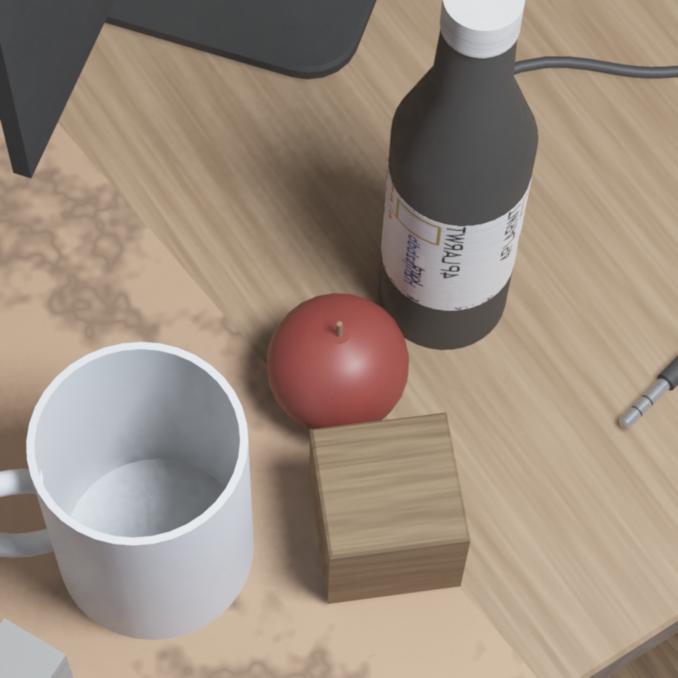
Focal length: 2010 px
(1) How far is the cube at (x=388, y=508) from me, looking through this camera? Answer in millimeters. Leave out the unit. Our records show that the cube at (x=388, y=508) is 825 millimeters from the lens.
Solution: 825
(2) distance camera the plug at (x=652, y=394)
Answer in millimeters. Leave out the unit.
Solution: 908
